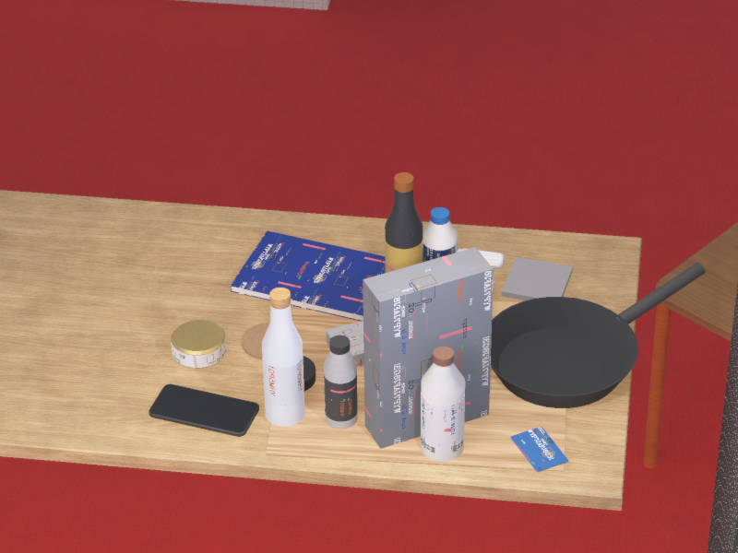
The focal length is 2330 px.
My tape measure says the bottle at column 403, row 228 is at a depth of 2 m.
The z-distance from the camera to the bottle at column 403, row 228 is 2 m.
